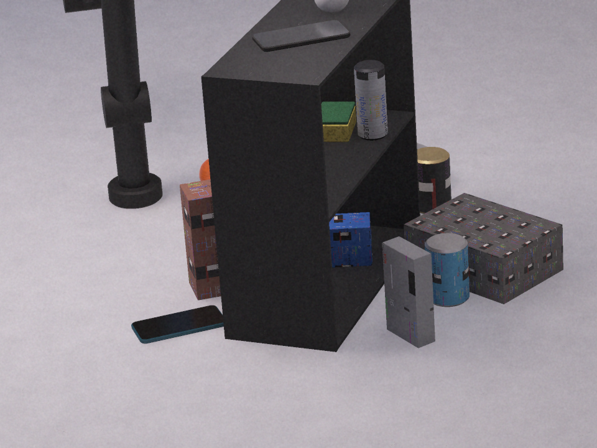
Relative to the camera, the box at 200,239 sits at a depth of 13 feet.
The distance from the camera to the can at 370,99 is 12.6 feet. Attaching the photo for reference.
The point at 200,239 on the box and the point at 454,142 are 2.5 feet apart.
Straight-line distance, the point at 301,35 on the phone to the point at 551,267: 2 feet.
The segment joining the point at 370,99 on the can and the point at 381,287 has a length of 1.1 feet.
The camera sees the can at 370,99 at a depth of 12.6 feet.
